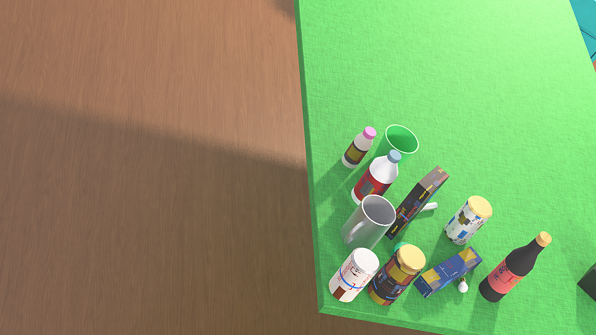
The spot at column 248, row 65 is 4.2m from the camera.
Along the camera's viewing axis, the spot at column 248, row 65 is 4.2m out.
